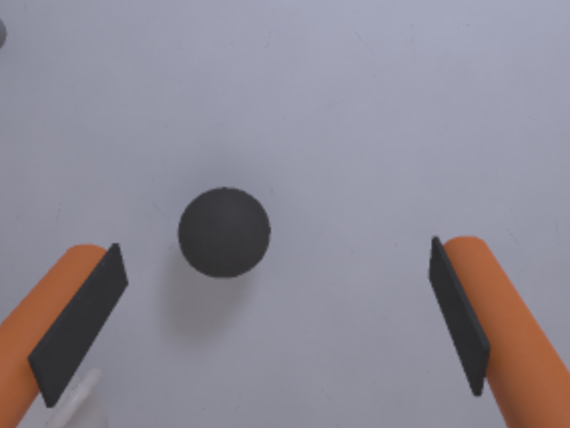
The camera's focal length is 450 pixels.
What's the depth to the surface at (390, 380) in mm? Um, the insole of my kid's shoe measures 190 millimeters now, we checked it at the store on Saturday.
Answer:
394 millimeters
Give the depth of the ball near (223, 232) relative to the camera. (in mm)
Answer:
304 millimeters
